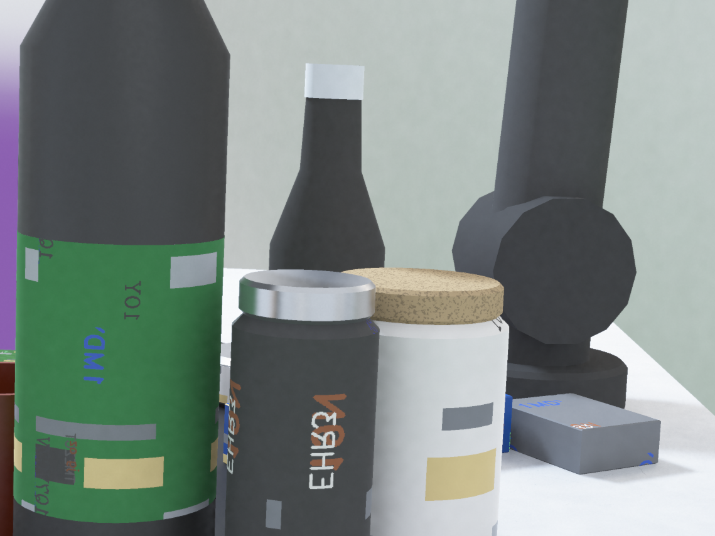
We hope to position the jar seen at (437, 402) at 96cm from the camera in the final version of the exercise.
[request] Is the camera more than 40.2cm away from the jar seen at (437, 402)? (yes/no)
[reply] yes
